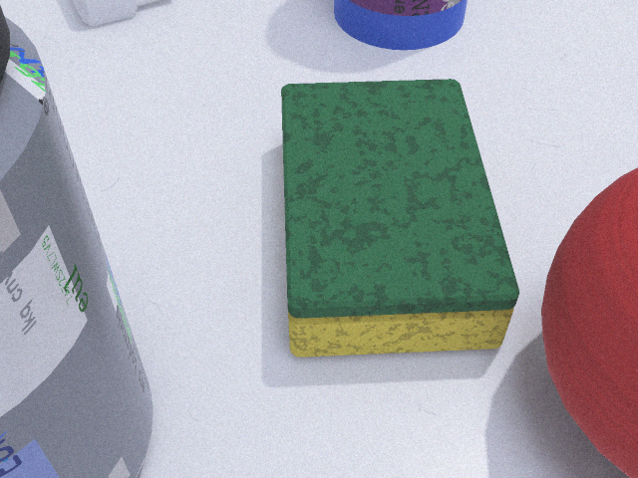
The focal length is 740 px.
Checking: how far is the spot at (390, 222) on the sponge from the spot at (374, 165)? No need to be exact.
About 2 centimetres, straight-line.

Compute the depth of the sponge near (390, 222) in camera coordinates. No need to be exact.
It's 19 centimetres away.

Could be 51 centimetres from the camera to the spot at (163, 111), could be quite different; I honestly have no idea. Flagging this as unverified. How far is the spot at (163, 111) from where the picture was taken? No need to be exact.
Its depth is about 26 centimetres.

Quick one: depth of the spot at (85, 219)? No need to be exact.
I'd say 13 centimetres.

